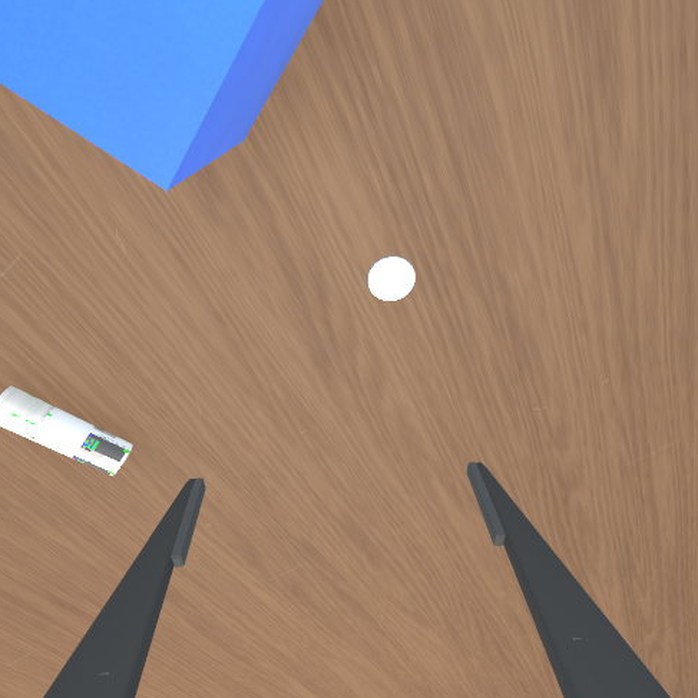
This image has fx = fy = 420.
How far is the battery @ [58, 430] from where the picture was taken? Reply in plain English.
The depth is 20.8 centimetres.

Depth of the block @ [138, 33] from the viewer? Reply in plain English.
Approximately 6.6 centimetres.

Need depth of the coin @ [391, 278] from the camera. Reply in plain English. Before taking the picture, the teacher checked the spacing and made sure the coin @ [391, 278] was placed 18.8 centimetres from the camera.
No need to estimate: it's 18.8 centimetres.

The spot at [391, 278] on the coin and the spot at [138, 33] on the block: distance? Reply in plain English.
I get 13.5 centimetres.

